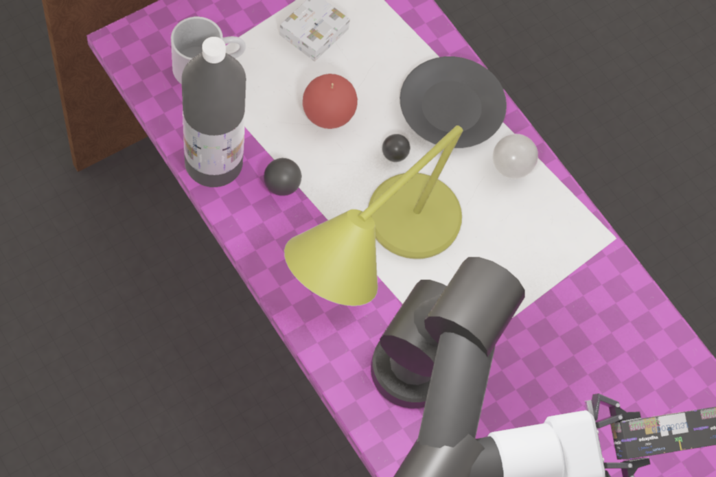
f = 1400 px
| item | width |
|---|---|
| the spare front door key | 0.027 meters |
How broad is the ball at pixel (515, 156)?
Approx. 0.07 meters.
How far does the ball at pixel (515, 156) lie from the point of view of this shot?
Approx. 2.05 meters.
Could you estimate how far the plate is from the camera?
Approx. 2.15 meters.
